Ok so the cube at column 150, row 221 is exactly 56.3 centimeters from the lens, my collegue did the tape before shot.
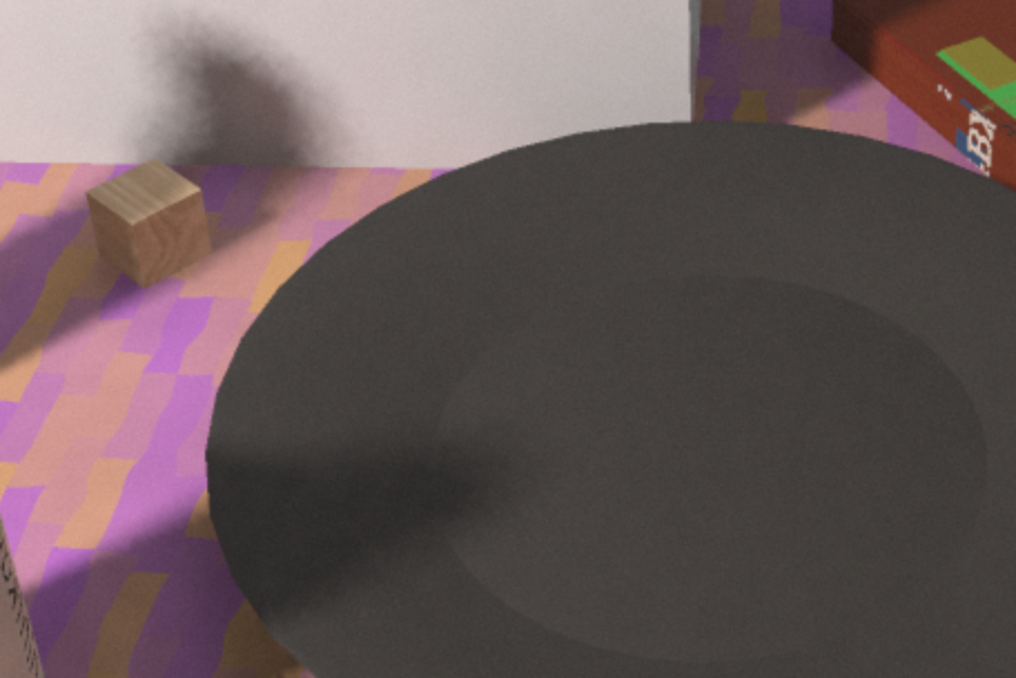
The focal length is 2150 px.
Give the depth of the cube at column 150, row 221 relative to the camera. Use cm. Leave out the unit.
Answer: 56.3
